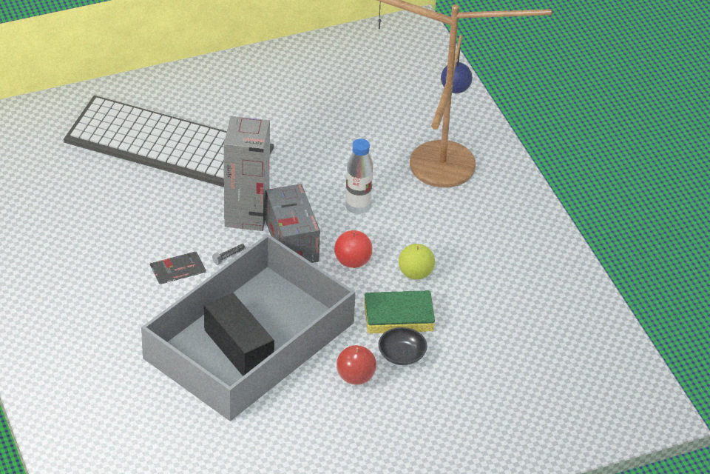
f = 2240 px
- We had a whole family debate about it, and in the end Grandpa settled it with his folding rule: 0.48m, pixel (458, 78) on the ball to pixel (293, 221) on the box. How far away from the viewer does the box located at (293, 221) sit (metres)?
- 4.38m
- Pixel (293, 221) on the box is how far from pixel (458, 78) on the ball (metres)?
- 0.48m
